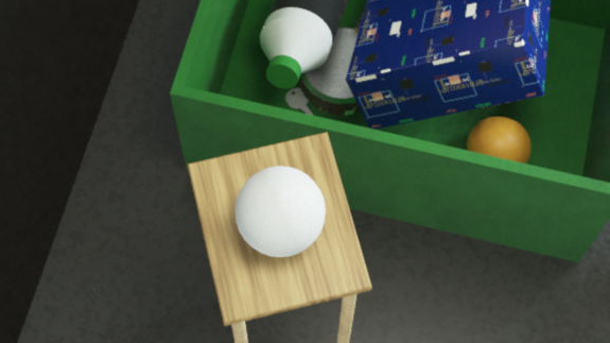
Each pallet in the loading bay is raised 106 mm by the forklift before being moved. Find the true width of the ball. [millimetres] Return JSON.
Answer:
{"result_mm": 57}
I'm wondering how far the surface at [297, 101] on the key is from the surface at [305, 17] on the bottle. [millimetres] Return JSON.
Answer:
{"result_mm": 116}
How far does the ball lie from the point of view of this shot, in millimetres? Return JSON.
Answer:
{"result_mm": 742}
